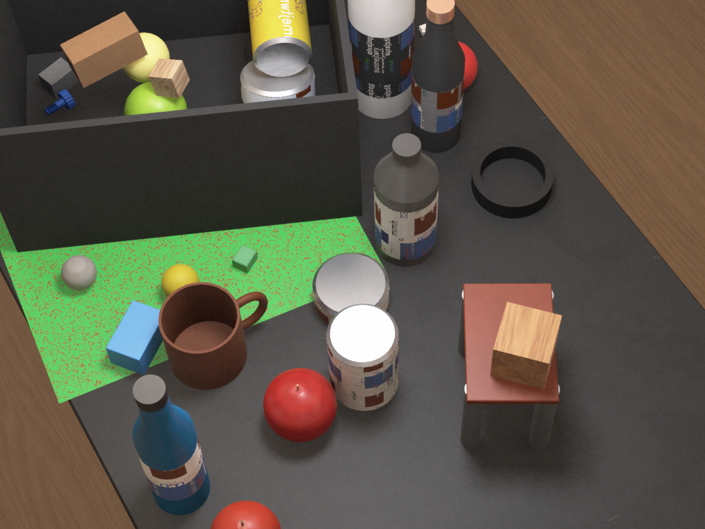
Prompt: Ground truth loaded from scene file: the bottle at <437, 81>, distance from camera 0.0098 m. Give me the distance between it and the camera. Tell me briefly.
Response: It looks closer to 1.61 m, so I'd double-check that 0.0098 m.

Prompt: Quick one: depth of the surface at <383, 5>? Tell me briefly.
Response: 1.59 m, roughly.

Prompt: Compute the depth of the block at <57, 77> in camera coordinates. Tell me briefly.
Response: It's roughly 1.76 m from the lens.

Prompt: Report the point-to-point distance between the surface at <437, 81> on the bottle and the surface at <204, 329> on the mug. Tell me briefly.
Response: It's about 0.38 m.

